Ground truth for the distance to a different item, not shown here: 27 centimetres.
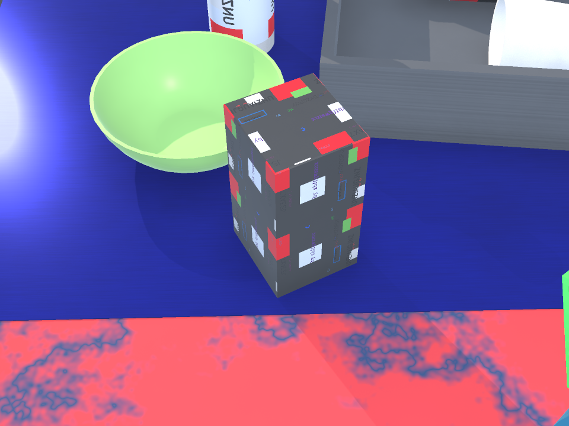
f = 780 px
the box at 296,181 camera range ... 47 centimetres
